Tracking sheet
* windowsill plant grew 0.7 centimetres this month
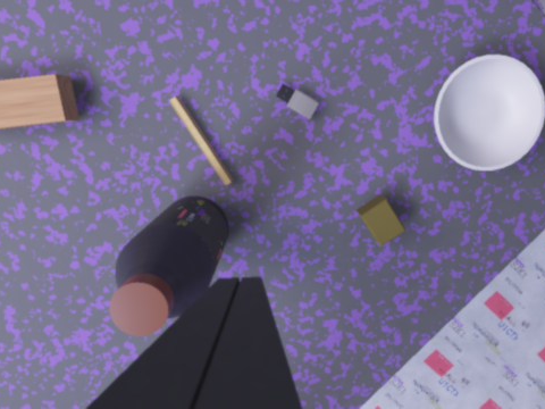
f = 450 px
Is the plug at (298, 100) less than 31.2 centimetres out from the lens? No
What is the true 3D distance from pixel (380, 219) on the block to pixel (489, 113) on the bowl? 13.4 centimetres
